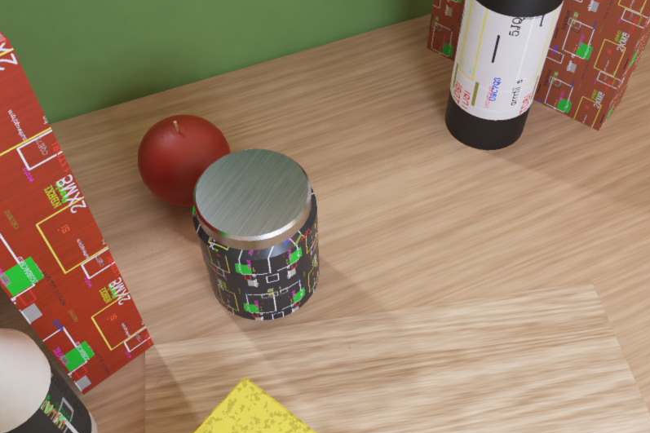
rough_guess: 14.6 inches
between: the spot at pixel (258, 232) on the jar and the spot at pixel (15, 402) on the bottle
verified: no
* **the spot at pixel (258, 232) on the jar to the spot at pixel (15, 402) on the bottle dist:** 6.8 inches.
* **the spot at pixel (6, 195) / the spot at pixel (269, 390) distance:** 9.5 inches.
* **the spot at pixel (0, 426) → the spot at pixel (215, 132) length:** 11.2 inches.
